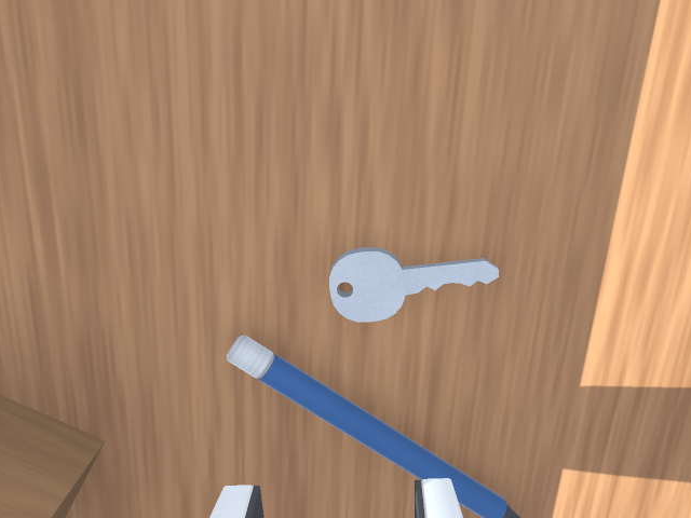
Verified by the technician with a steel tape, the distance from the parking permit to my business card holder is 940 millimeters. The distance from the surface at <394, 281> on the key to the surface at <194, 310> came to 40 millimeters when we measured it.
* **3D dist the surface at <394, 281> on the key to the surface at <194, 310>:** 40 millimeters
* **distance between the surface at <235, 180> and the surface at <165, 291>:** 27 millimeters
